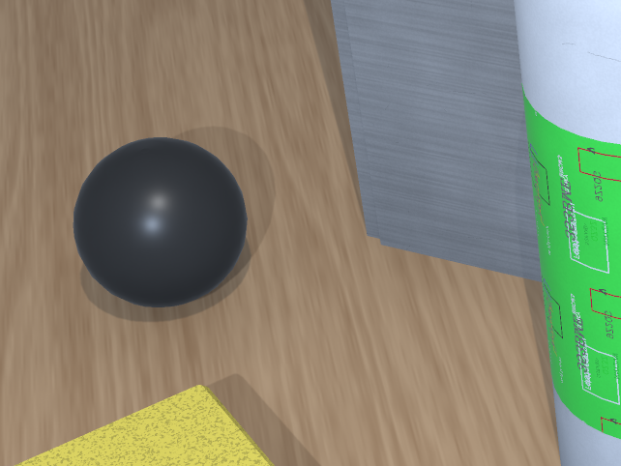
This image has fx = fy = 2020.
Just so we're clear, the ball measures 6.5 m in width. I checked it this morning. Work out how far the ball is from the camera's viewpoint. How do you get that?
6.5 m can't be right, so I'll go by the picture.
Physical span: about 6.5 cm
Edges: (73, 222), (247, 222)
Apparent span = 247 - 73 = 174 px
Distance from the camera = focal length * physical span / apparent span = 2020 * 6.5 / 174 = 75.5 cm
